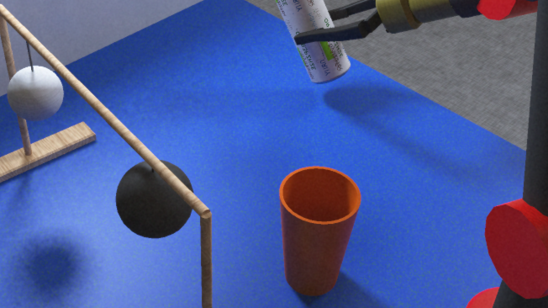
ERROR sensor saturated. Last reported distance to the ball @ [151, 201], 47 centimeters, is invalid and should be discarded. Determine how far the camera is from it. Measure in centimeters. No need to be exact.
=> 59
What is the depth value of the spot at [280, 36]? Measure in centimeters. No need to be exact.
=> 110
